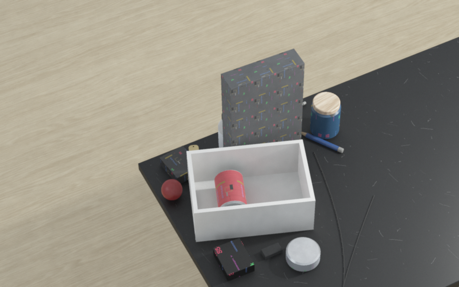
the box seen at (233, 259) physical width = 0.08 m
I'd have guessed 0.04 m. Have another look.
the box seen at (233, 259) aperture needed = 0.08 m
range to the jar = 2.95 m
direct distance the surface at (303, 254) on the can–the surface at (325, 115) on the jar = 0.41 m
